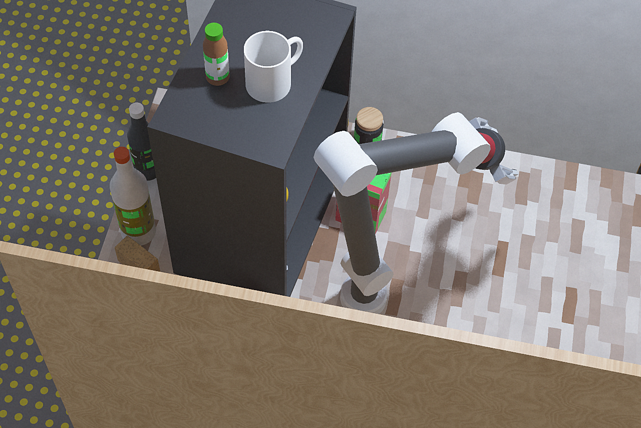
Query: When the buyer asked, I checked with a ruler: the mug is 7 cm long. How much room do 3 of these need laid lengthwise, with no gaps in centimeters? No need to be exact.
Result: 21
